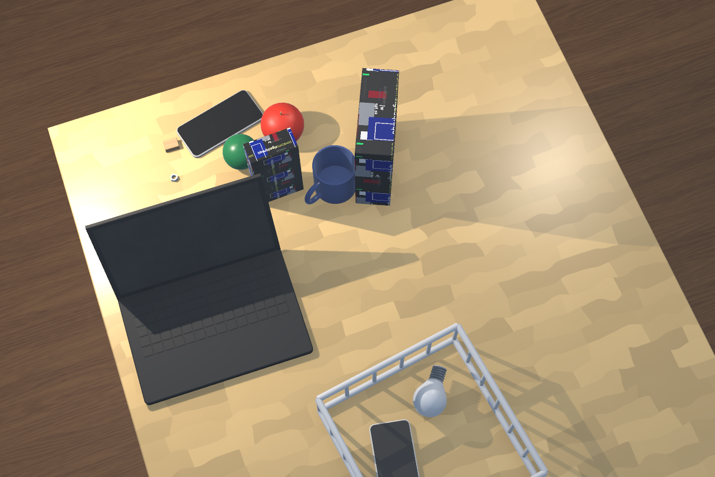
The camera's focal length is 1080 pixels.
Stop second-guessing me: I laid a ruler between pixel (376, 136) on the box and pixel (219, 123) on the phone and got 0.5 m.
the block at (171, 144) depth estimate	2.7 m.
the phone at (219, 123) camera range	2.7 m.
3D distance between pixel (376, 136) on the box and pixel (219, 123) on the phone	0.5 m.
